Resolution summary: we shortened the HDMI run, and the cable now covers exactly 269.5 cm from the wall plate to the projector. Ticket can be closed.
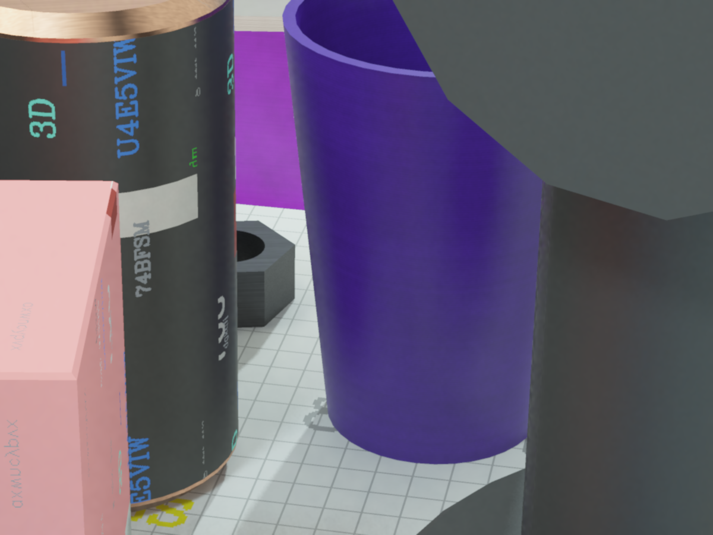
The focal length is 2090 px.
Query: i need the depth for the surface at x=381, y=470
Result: around 50.2 cm
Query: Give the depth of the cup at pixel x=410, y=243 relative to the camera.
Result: around 47.2 cm
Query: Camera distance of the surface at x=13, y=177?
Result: around 44.3 cm
